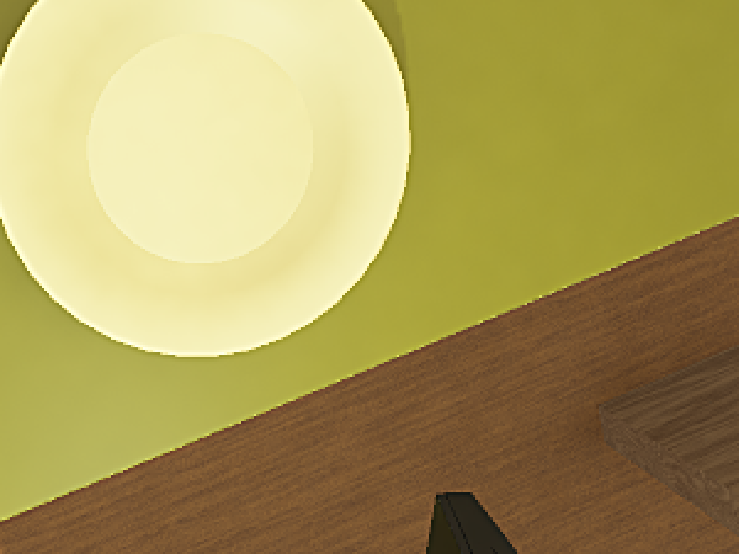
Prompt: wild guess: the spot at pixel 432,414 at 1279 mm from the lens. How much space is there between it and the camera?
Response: Roughly 1561 mm.

